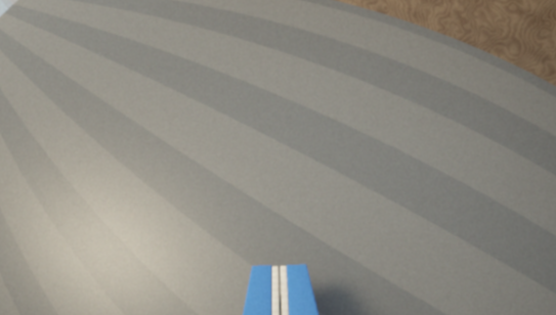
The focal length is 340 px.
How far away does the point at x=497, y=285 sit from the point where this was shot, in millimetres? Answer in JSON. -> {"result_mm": 93}
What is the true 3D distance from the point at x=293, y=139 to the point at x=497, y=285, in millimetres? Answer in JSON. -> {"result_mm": 98}
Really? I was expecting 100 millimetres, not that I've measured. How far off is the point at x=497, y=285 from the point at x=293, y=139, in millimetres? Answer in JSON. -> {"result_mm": 98}
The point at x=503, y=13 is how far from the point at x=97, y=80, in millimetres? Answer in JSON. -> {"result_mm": 487}
